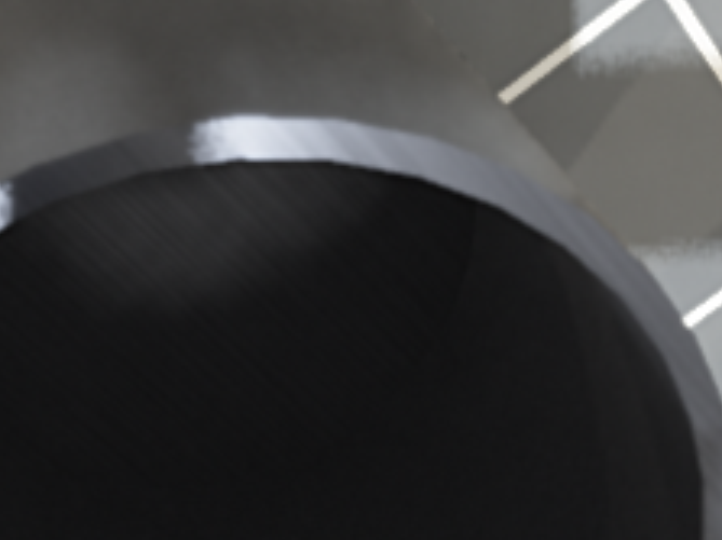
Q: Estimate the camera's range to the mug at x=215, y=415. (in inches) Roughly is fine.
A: Roughly 8 inches.
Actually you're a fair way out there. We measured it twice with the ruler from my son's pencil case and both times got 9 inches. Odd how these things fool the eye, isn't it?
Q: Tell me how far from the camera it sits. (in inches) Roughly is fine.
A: 9 inches, going by the figure you gave.
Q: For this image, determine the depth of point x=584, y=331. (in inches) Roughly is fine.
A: The camera is 7 inches from point x=584, y=331.
